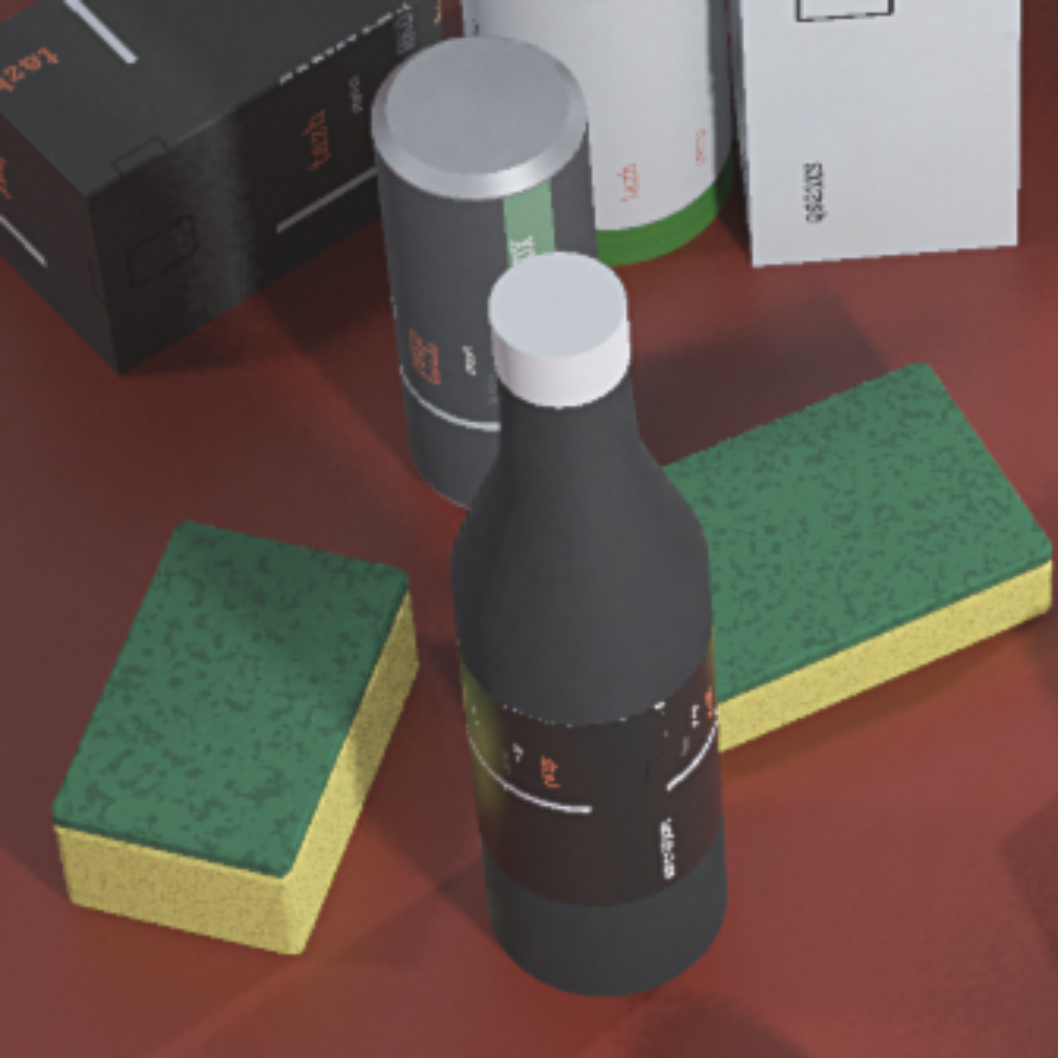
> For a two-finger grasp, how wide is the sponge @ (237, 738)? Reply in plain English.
7 centimeters wide.
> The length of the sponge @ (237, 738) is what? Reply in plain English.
I'd say 10 centimeters.
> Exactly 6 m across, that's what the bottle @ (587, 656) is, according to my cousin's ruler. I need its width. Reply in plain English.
That 6 m doesn't fit this picture. I'd estimate 6 centimeters.
